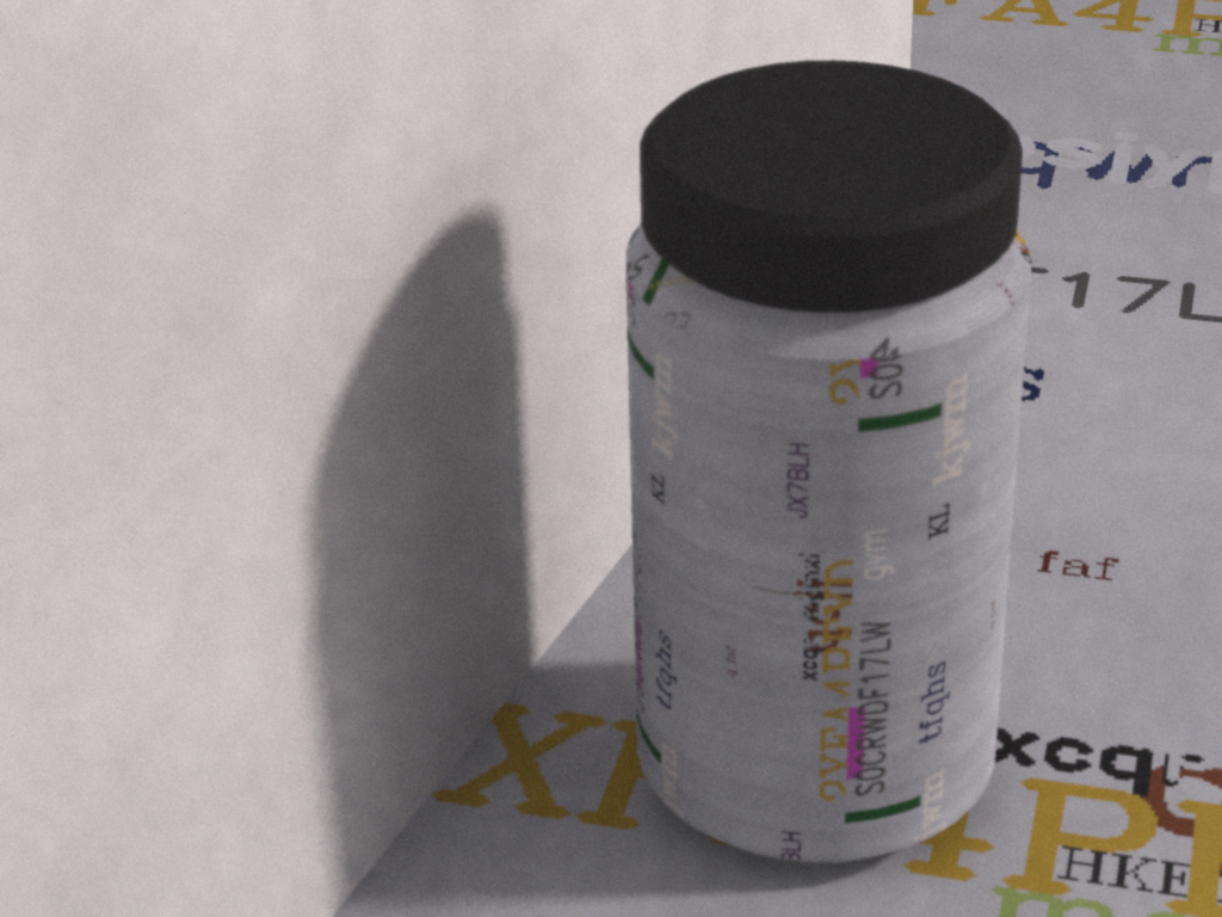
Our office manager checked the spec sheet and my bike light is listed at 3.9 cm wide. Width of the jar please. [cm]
The jar has a width of 5.8 cm.

